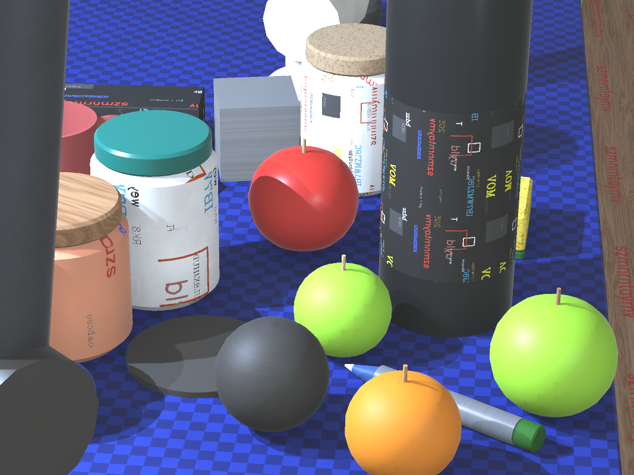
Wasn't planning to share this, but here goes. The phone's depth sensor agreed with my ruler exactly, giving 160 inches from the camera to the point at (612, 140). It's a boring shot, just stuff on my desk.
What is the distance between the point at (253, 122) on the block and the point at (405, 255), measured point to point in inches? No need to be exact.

13

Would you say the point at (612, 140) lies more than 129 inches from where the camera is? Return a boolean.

True

